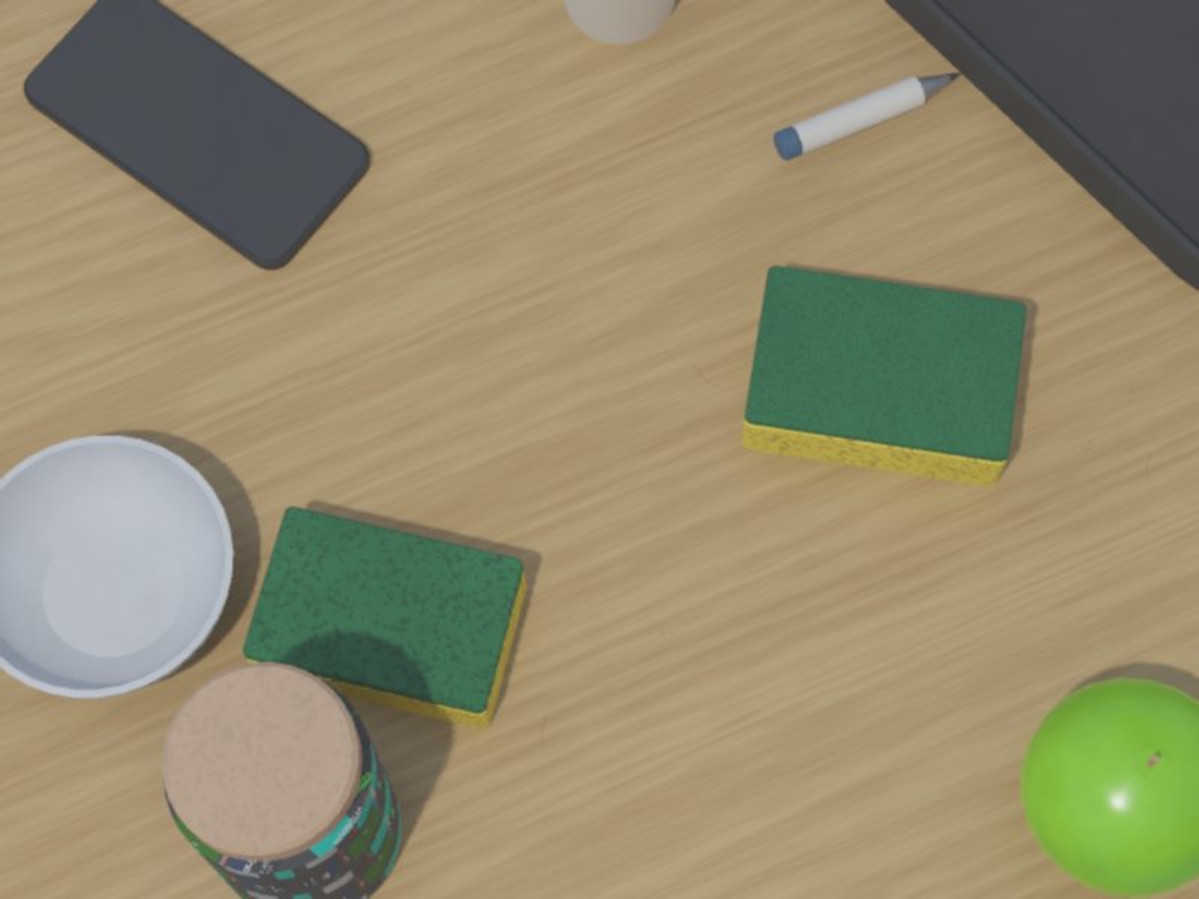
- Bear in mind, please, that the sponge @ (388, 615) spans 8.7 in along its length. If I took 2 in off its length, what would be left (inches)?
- 6.7 in
